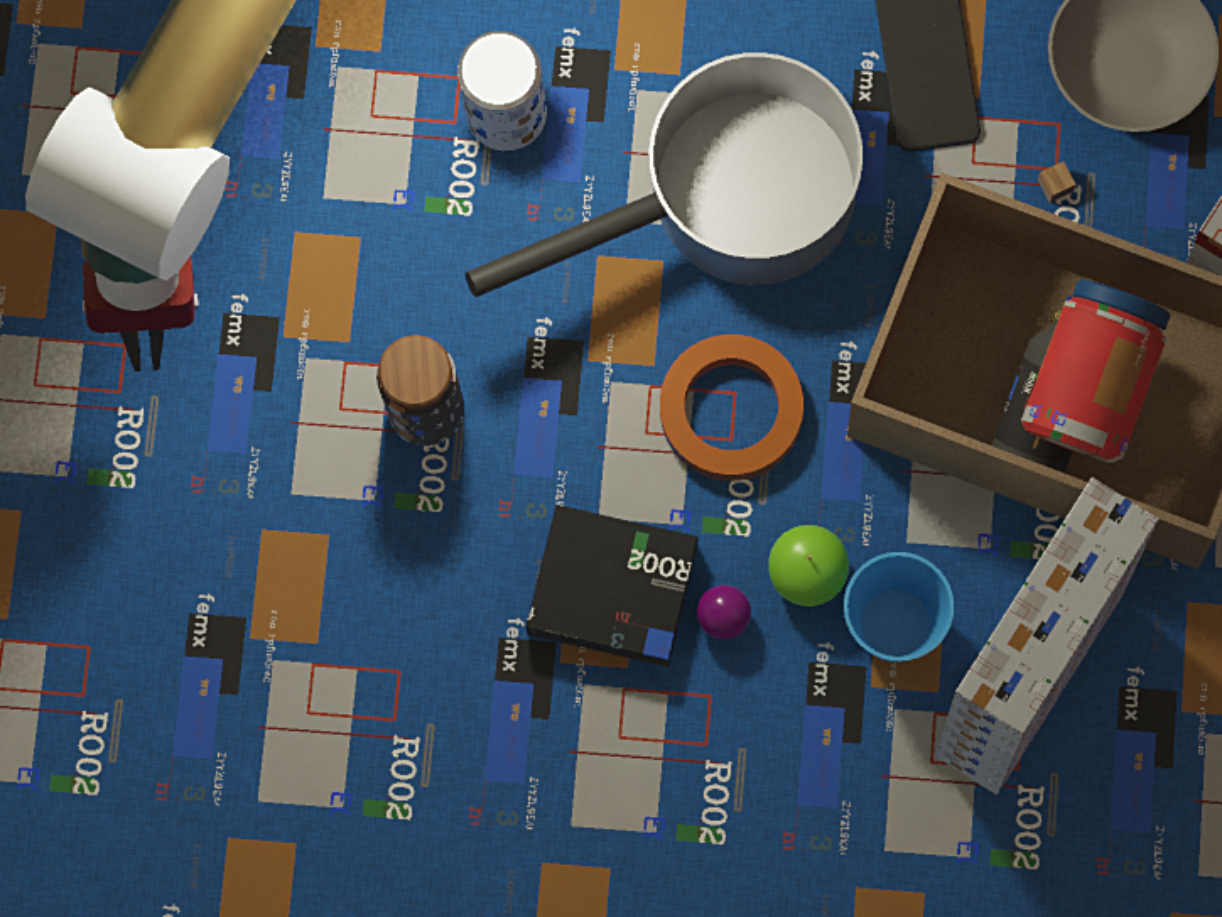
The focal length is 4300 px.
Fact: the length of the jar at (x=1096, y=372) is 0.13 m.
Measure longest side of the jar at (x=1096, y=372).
0.13 m
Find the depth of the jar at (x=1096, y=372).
3.33 m
